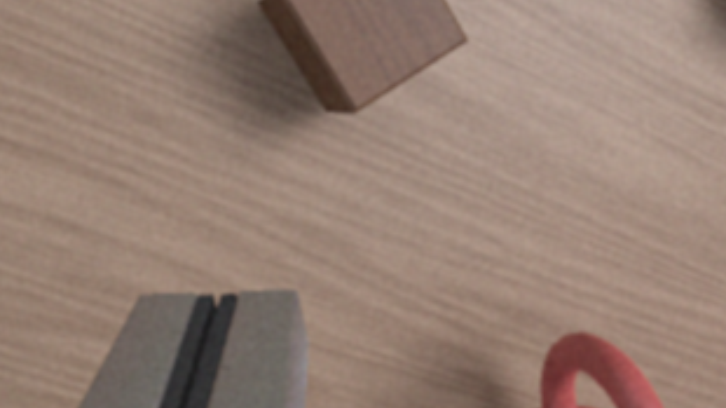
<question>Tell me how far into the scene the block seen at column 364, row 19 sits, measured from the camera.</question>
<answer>7.7 in</answer>
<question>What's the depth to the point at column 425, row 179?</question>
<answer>9.5 in</answer>
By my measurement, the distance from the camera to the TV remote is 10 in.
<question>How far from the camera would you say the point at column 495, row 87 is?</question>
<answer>9.6 in</answer>
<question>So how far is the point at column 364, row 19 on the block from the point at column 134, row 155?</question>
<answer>2.8 in</answer>
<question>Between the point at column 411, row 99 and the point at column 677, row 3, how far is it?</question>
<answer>3.9 in</answer>
